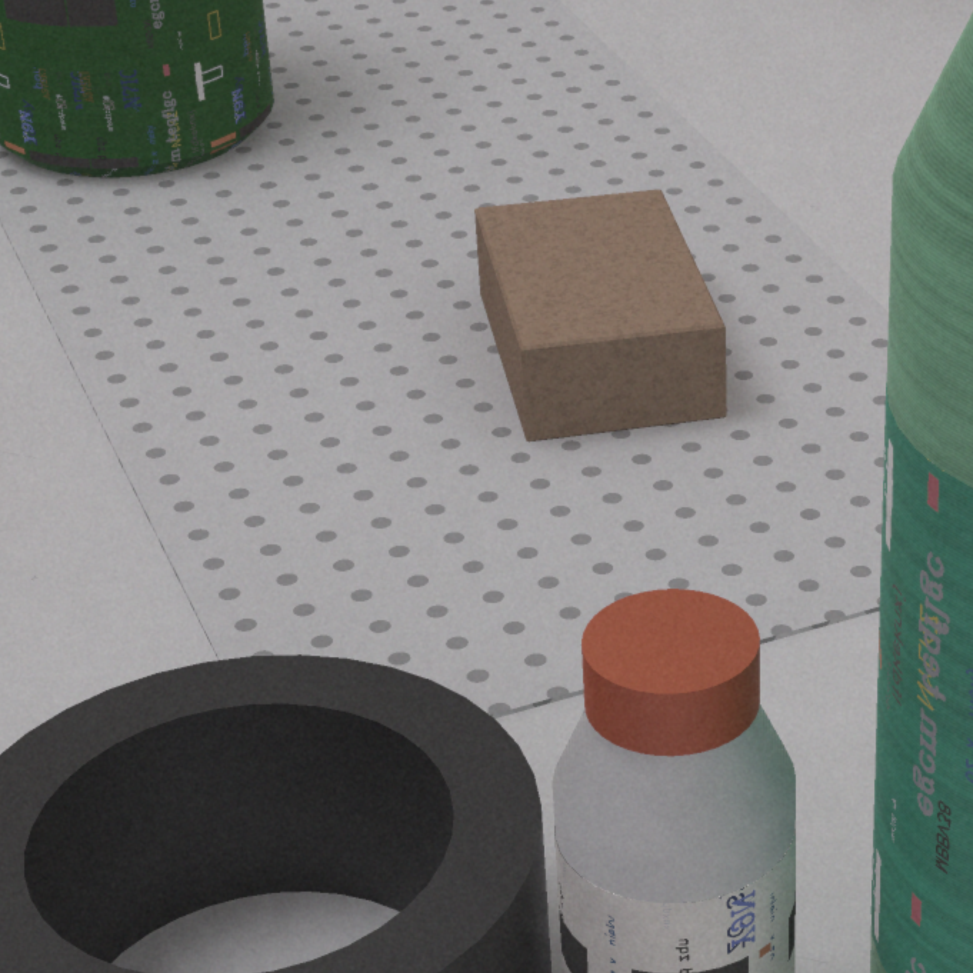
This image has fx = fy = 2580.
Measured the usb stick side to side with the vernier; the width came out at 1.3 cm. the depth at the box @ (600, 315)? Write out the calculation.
Physical size ≈ 6.1 cm
Edge pixels: (490, 326), (711, 299)
Size in pixels = sqrt((711 - 490)^2 + (326 - 299)^2) = 223 px
Depth = focal length * physical size / size in pixels = 2580 * 6.1 / 223 = 70.6 cm
